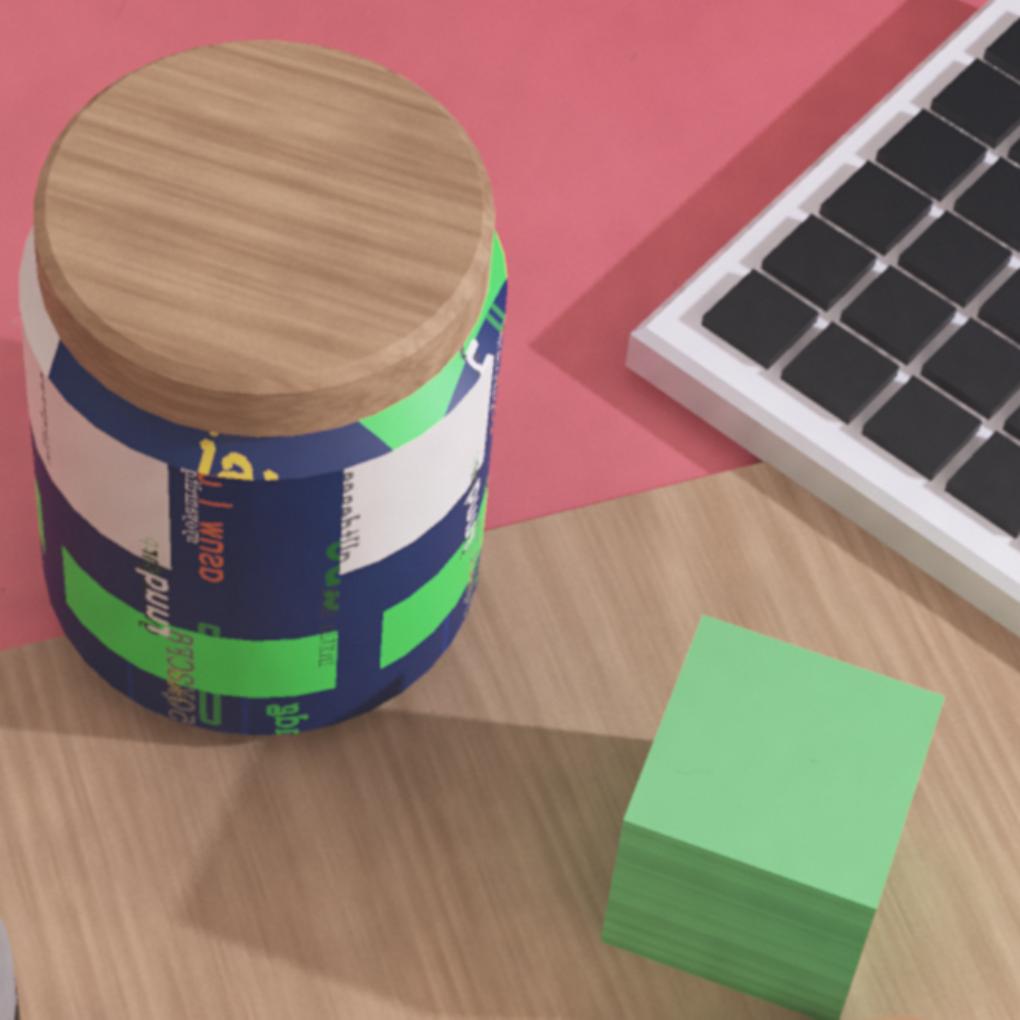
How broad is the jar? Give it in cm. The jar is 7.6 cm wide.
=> 7.6 cm
